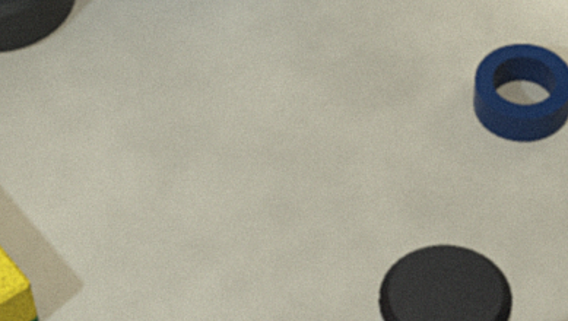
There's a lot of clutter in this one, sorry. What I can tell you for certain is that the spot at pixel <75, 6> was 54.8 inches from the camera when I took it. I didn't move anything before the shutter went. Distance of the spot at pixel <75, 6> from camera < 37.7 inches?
No
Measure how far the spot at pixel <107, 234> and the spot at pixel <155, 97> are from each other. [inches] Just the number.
4.6
